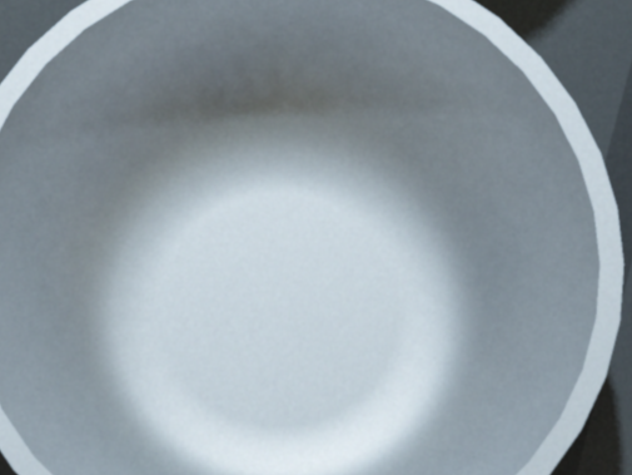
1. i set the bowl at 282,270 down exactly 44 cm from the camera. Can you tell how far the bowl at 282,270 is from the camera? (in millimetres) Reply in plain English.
I'll go with the given 440 millimeters.
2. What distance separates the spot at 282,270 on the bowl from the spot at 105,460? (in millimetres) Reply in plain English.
It comes to 37 millimeters.
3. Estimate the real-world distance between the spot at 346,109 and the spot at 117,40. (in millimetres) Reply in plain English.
I get 34 millimeters.
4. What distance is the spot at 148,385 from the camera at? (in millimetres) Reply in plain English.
The depth is 435 millimeters.
